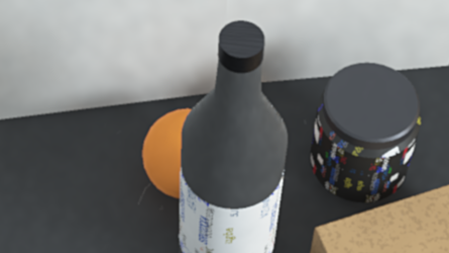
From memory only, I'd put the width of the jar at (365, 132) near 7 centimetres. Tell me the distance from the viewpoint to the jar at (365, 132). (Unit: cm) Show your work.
Actual span ≈ 8.1 cm
Opposite edges: (316, 120), (414, 144)
Span in the image = √((414 - 316)² + (144 - 120)²) = 101 px
Focal length ≈ 1220 px
Distance from the camera = focal length · actual span / span in the image = 1220 · 8.1 / 101 = 97.8 cm
